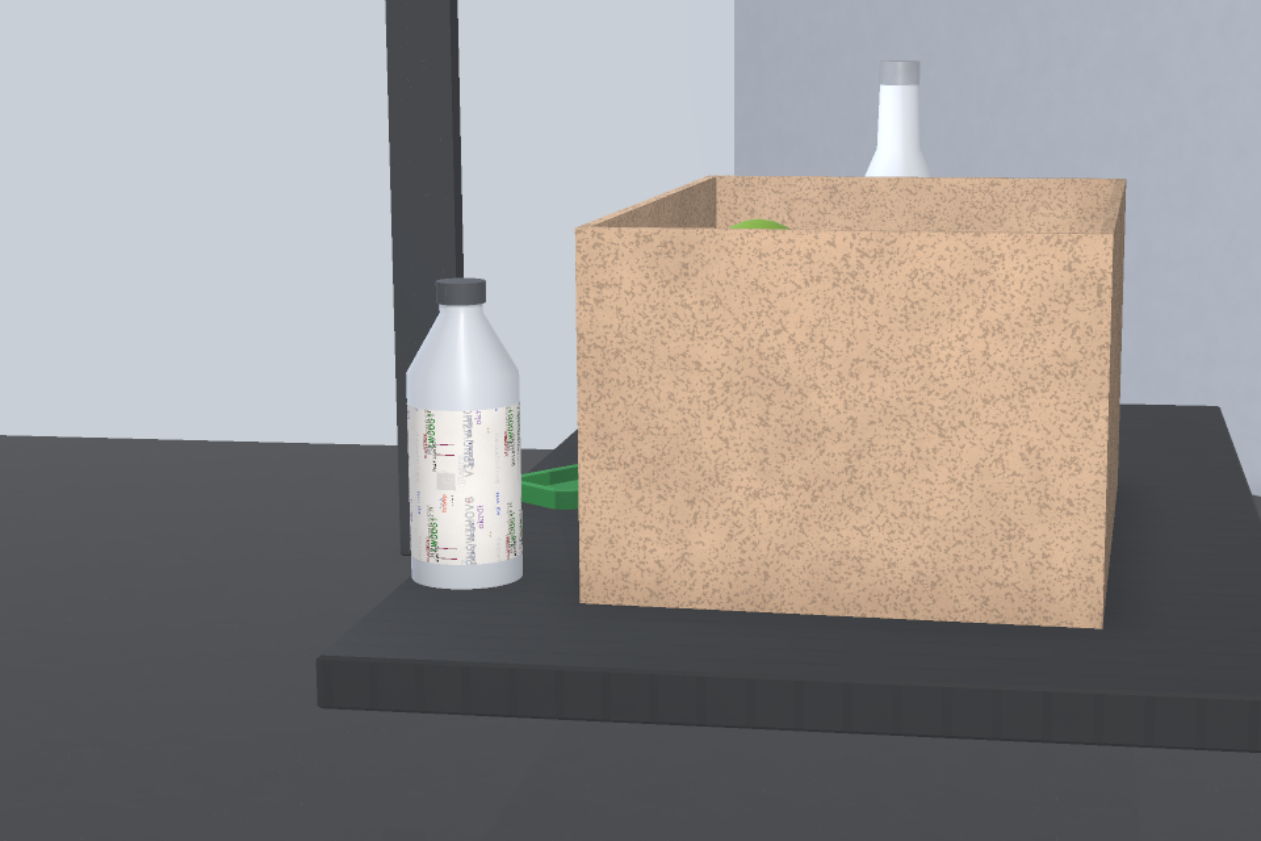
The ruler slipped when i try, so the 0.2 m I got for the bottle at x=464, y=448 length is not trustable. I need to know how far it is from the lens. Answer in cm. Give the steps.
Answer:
True span ≈ 18.5 cm
Endpoints: (460, 279), (467, 588)
Apparent span = √((467 − 460)² + (588 − 279)²) = 309 px
Focal length ≈ 2330 px
Distance = focal length × true span / apparent span = 2330 × 18.5 / 309 = 139.5 cm
